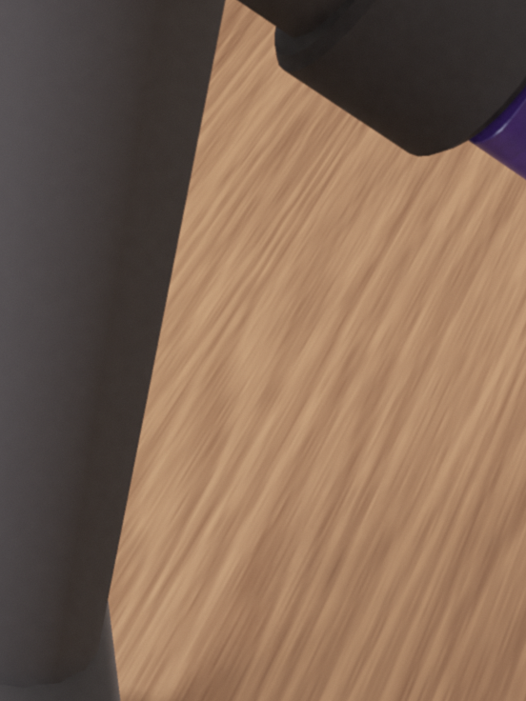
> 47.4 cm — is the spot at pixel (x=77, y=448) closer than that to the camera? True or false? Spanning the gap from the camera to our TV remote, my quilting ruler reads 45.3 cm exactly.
true
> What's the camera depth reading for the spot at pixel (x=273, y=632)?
68 cm
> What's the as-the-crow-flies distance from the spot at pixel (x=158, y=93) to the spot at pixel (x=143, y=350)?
8.8 cm
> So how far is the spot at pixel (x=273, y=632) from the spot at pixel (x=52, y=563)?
30.6 cm
